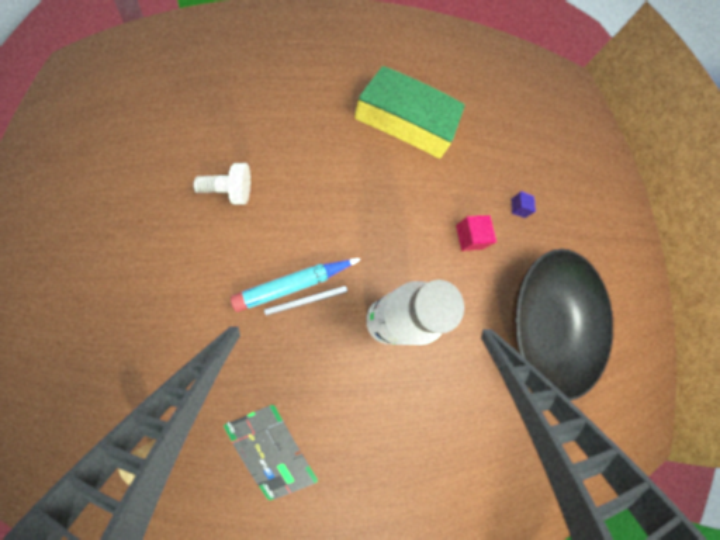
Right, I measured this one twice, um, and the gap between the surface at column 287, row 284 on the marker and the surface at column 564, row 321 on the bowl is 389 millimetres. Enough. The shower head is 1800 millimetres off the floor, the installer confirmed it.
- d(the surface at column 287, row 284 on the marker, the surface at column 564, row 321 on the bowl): 389 millimetres
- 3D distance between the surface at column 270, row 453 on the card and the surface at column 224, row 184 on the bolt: 307 millimetres
